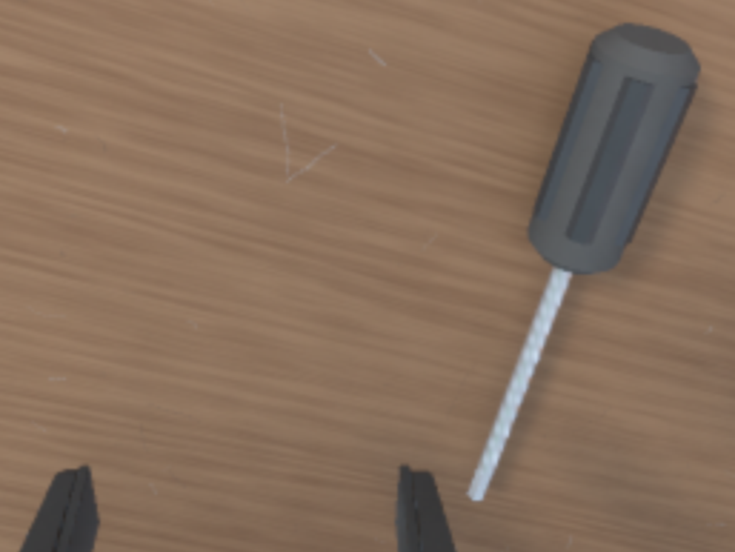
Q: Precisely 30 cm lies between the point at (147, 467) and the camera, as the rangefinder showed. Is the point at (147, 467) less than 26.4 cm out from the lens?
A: No
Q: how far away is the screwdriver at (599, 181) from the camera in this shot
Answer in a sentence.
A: The screwdriver at (599, 181) sits 21.3 cm from the camera.
